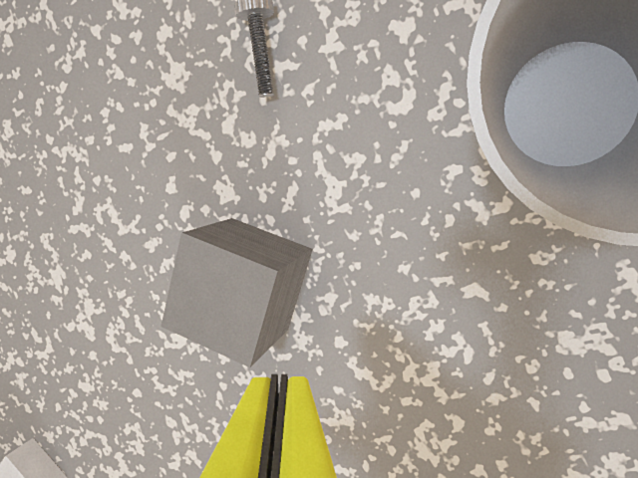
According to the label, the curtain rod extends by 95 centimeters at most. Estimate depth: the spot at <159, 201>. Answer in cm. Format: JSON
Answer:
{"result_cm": 28.1}
